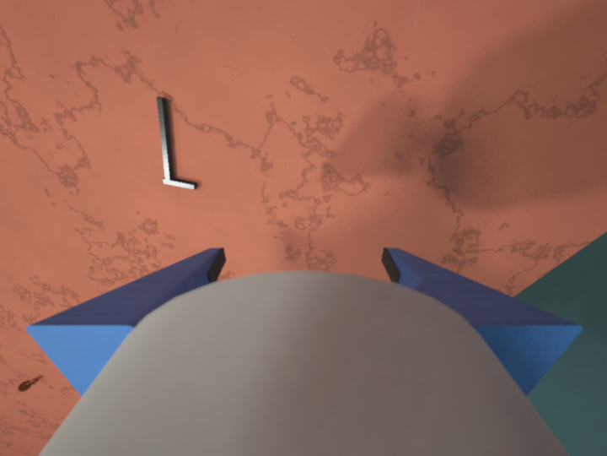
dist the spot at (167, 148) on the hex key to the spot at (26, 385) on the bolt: 41 cm
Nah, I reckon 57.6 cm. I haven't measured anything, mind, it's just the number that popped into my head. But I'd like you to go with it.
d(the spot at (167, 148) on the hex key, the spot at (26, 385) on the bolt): 41 cm
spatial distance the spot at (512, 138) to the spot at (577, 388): 37.1 cm
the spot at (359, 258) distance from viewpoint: 18.8 cm
